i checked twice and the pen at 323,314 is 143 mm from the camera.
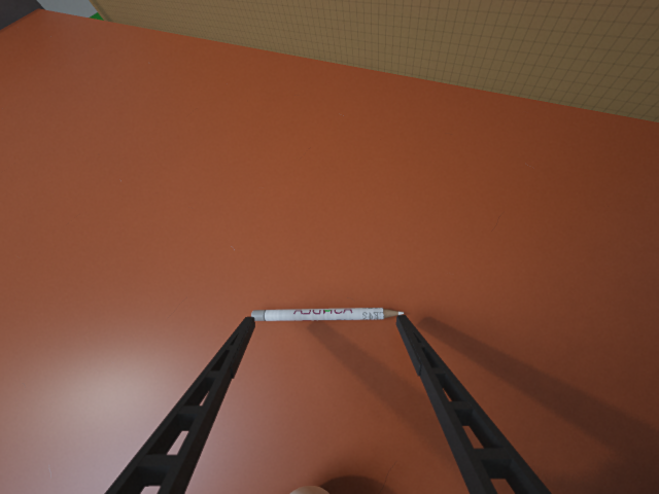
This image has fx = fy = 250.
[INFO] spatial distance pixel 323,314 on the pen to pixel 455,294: 75 mm
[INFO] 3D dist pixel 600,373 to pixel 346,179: 174 mm
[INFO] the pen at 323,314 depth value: 143 mm
